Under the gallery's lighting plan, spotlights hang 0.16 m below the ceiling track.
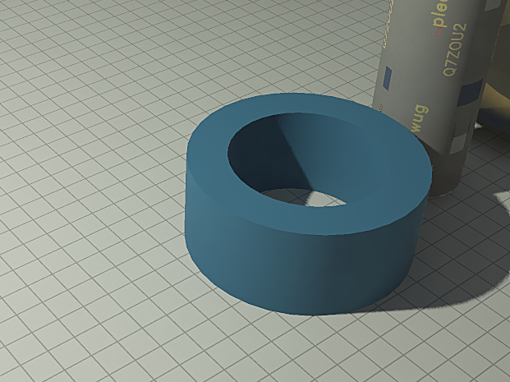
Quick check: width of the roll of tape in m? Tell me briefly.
Somewhere near 0.109 m.
